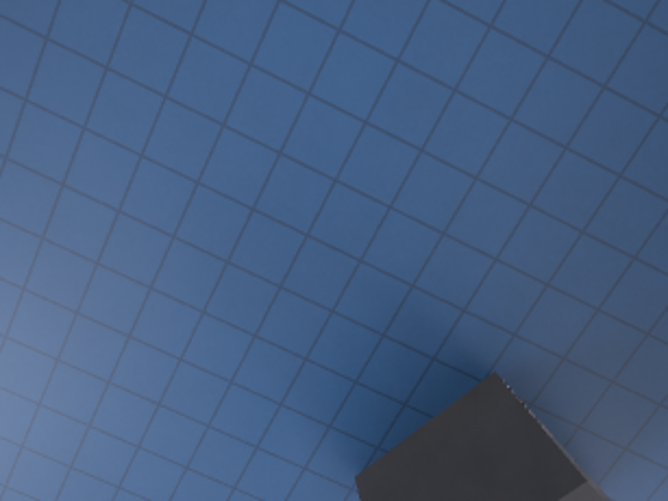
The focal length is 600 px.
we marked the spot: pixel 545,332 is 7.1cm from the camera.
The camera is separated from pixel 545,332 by 7.1cm.
